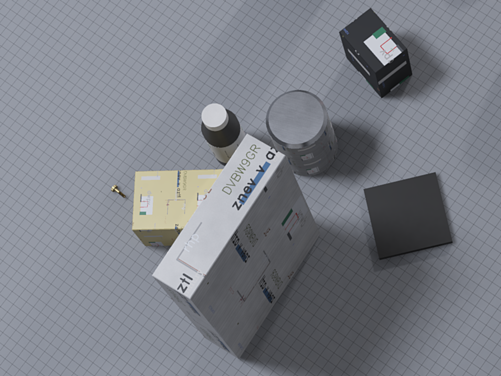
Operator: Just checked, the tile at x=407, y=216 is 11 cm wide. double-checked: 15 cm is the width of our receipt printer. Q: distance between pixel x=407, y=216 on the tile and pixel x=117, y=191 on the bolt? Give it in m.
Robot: ~0.45 m
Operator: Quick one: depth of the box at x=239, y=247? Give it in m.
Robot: ~2.14 m
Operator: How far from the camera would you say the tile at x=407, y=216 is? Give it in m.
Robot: ~2.43 m
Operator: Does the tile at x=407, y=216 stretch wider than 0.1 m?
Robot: Yes
